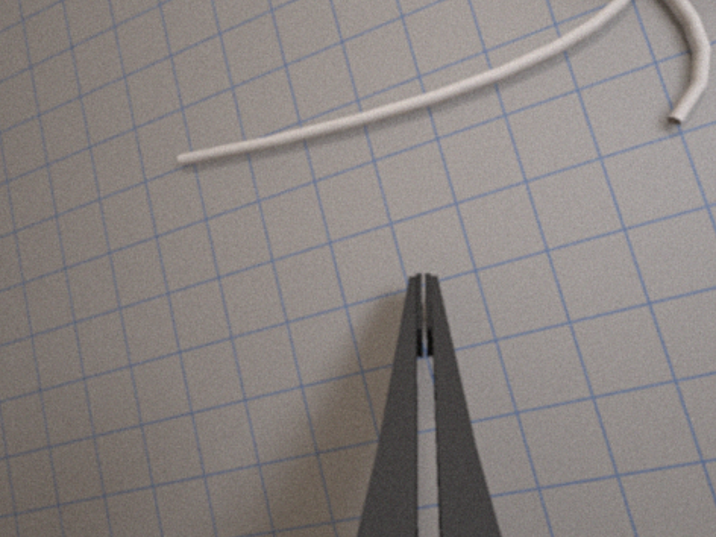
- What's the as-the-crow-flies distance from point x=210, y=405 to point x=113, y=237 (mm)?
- 95 mm
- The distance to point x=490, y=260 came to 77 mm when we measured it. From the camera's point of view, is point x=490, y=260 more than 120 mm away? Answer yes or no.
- no
